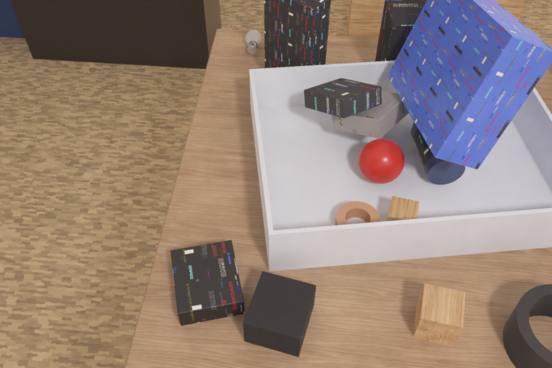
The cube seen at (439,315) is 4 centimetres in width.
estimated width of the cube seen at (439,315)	4 centimetres
